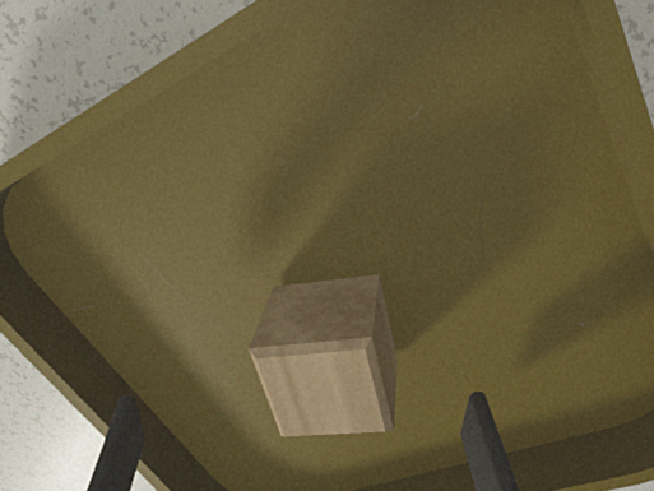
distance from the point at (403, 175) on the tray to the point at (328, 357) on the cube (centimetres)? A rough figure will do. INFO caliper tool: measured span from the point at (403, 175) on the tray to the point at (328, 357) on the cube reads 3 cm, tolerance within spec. 3 cm
